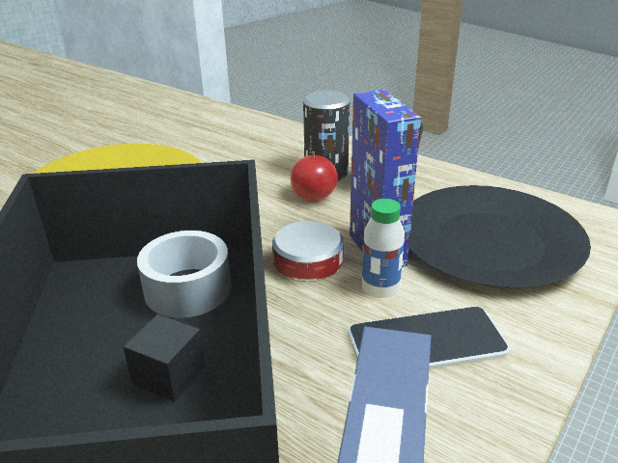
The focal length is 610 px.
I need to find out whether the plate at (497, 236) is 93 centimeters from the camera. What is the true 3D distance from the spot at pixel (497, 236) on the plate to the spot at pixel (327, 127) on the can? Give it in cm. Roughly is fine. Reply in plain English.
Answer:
A string stretched from the spot at pixel (497, 236) on the plate to the spot at pixel (327, 127) on the can would measure 27 centimeters.
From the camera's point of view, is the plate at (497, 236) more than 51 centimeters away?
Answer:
Yep
